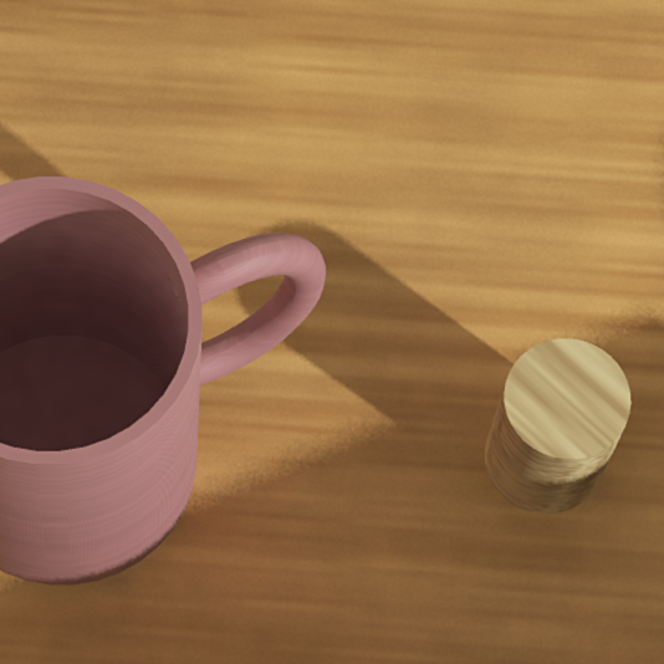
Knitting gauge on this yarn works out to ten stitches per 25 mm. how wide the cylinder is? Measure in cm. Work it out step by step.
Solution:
Depth ≈ 76.8 cm
Edges: (497, 405), (615, 446)
Span in pixels = √((615 − 497)² + (446 − 405)²) = 125 px
Focal length ≈ 3190 px
Physical span = depth × span in pixels ÷ focal length = 76.8 × 125 ÷ 3190 = 3.0 cm
